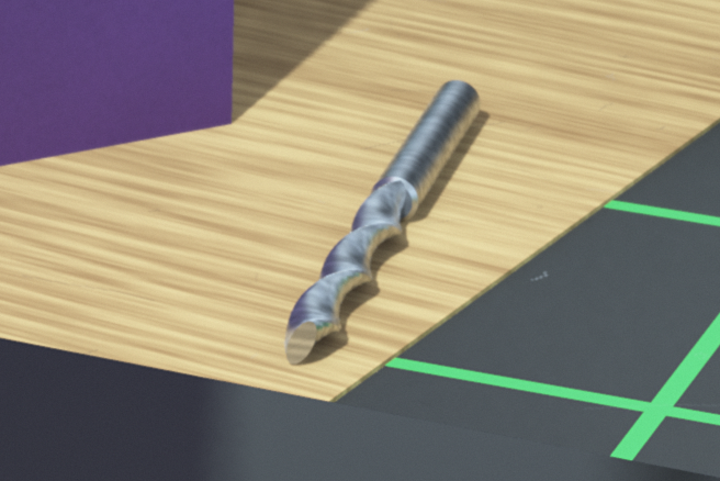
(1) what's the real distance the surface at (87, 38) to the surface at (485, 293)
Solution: 6.8 cm
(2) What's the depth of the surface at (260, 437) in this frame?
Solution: 48.9 cm
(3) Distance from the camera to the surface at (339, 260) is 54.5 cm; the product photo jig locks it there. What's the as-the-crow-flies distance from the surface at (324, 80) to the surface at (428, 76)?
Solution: 1.5 cm
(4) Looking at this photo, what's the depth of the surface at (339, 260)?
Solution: 54.5 cm
